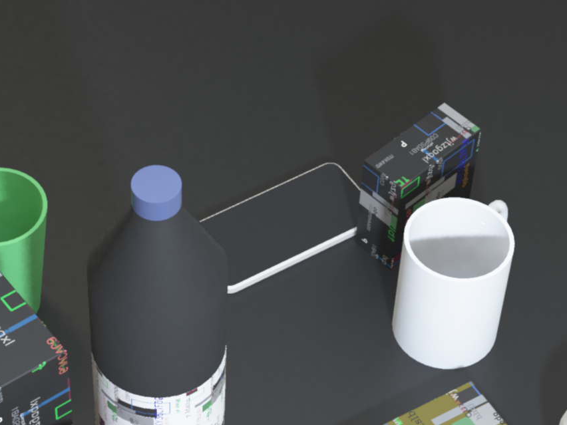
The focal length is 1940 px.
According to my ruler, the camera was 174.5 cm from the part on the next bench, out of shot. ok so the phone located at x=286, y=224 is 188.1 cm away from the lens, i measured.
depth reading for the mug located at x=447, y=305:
171.8 cm.
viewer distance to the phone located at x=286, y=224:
188.1 cm.
